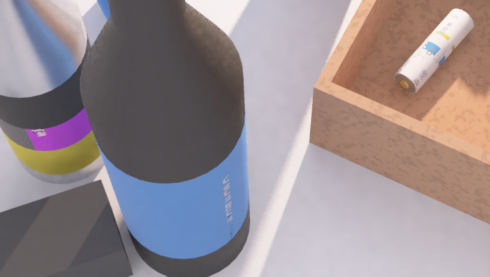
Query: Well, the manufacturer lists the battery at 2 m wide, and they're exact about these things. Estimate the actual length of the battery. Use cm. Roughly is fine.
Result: approximately 7 centimeters
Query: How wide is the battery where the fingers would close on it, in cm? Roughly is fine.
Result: I think there's been a mix-up: it looks like 2 centimeters, not 2 m.
